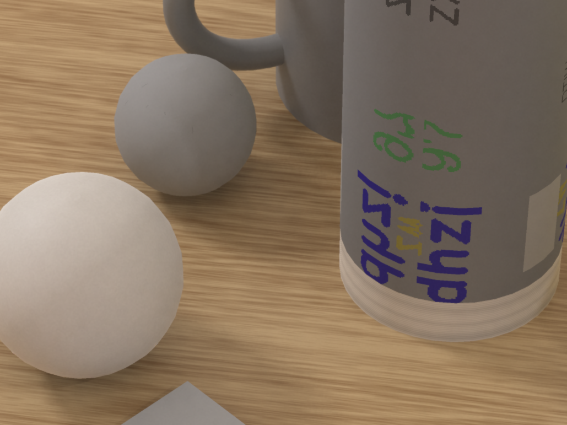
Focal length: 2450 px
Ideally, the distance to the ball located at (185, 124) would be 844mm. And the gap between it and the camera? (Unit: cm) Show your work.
Physical span ≈ 4.2 cm
Edge pixels: (114, 124), (255, 124)
Span in the image = 255 - 114 = 141 px
Distance = focal length · physical span / span in the image = 2450 · 4.2 / 141 = 73.0 cm
